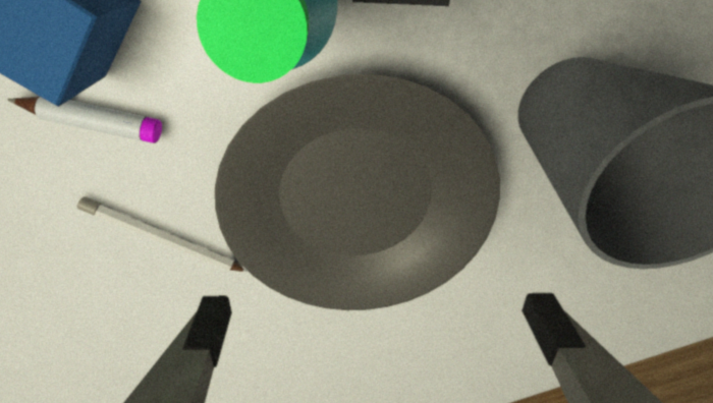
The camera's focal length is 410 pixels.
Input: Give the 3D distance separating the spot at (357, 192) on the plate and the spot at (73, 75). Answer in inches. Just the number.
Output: 7.3
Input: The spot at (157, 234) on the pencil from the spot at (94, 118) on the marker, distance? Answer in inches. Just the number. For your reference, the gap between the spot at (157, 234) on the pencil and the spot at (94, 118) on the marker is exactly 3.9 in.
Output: 3.9
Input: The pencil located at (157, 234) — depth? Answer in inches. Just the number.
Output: 12.1
